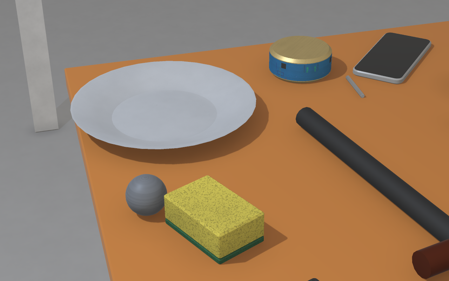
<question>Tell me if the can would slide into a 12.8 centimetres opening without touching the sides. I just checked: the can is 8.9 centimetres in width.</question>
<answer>yes</answer>
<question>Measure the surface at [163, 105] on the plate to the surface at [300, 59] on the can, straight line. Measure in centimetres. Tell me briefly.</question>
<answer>Straight line: 20.5 centimetres.</answer>
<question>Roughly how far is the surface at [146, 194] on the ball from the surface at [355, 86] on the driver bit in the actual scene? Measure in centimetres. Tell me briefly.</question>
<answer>Straight line: 40.5 centimetres.</answer>
